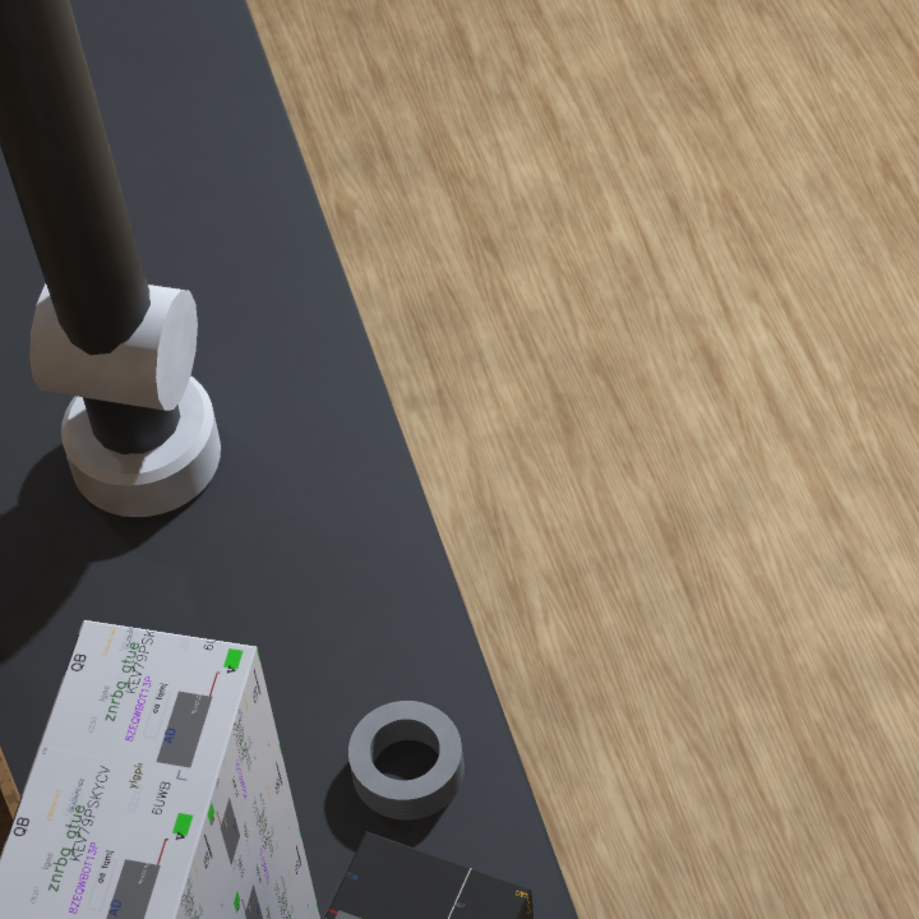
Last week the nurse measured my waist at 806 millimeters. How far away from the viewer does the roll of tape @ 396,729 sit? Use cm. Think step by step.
Actual size ≈ 5.0 cm
Endpoints: (352, 769), (461, 751)
Apparent size = √((461 − 352)² + (769 − 751)²) = 110 px
Focal length ≈ 2420 px
Distance from the camera = focal length × actual size / apparent size = 2420 × 5.0 / 110 = 110.0 cm
